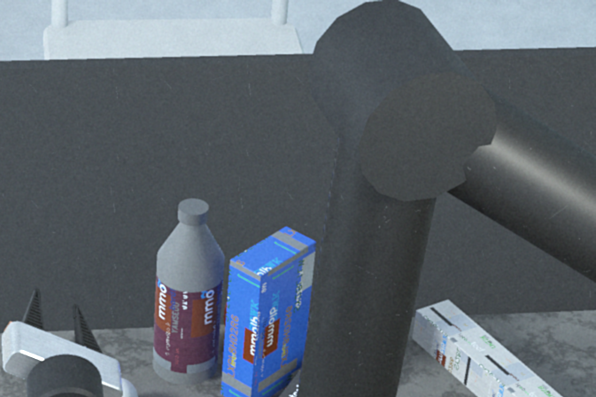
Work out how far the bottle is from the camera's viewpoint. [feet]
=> 6.2
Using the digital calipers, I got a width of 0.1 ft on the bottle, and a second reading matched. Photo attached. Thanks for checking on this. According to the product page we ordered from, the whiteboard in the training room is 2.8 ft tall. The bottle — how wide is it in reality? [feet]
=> 0.1
